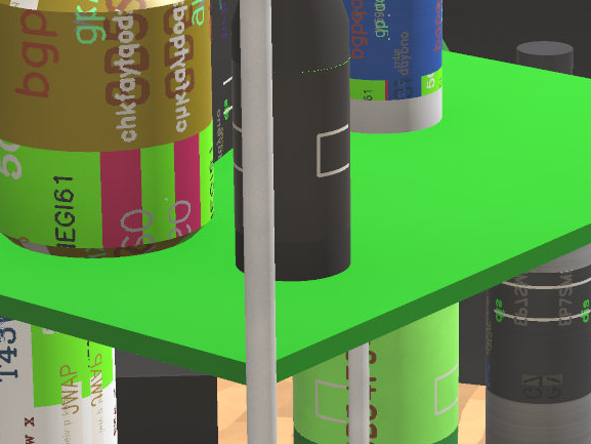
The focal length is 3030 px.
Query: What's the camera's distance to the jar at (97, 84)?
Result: roughly 112.7 cm
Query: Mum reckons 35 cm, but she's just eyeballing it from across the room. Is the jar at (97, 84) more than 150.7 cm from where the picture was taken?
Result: no
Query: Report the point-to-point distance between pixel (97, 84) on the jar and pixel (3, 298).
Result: roughly 8.7 cm
